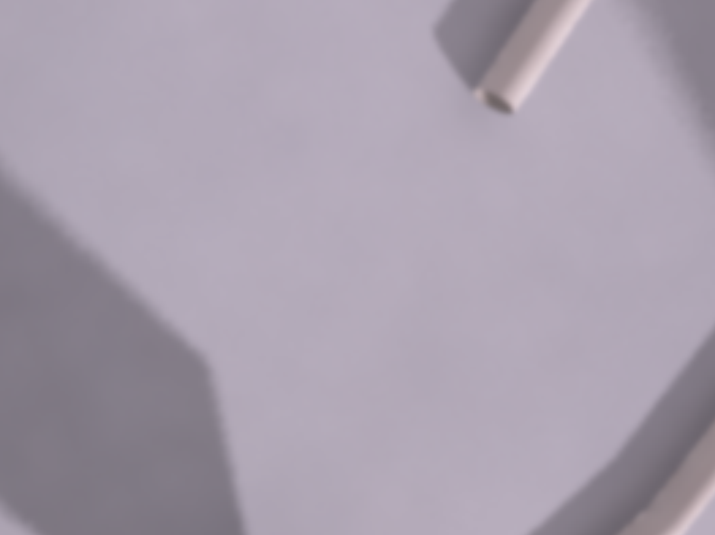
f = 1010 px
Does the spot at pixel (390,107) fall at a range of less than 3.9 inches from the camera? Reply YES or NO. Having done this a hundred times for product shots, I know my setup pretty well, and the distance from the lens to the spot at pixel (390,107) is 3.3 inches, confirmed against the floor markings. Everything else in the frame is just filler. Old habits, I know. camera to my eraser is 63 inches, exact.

YES.

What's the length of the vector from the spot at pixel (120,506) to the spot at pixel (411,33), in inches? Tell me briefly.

1.7 inches

